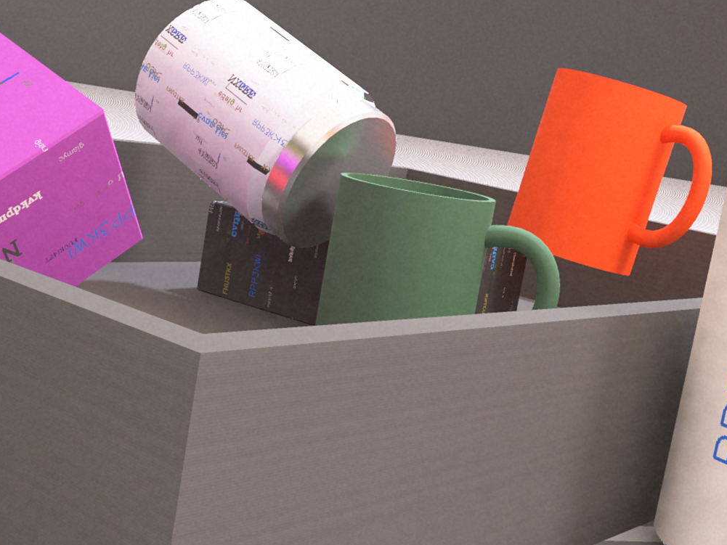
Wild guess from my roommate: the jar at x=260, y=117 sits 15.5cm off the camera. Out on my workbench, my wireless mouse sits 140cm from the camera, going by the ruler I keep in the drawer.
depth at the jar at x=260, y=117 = 56cm
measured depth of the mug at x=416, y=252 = 52.2cm
